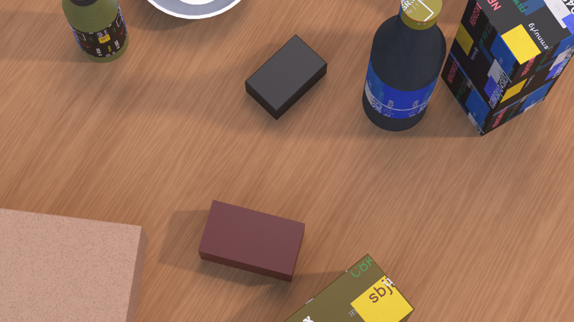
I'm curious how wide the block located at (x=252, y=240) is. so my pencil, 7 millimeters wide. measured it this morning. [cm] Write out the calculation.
Depth ≈ 104.2 cm
Opposite edges: (243, 270), (259, 212)
Span in the image = √((259 − 243)² + (270 − 212)²) = 60 px
Focal length ≈ 1210 px
True span = depth × span in the image ÷ focal length = 104.2 × 60 ÷ 1210 = 5.2 cm
